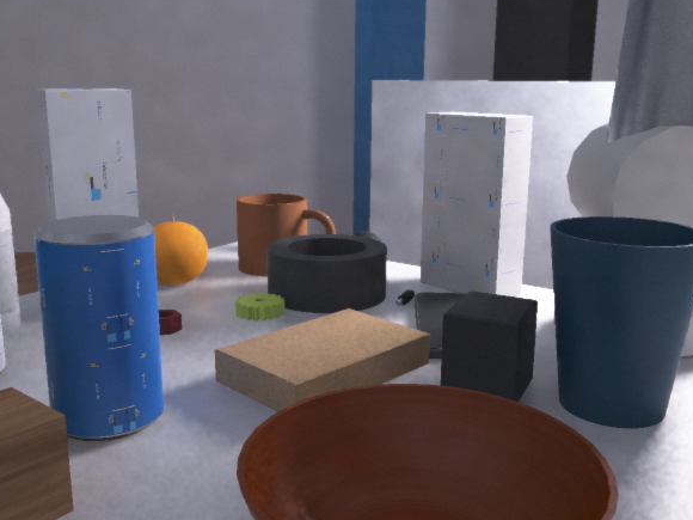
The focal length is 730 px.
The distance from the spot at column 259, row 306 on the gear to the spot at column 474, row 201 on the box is 22.3cm.
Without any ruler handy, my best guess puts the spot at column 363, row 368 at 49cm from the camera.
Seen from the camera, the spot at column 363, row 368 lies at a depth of 48.8cm.
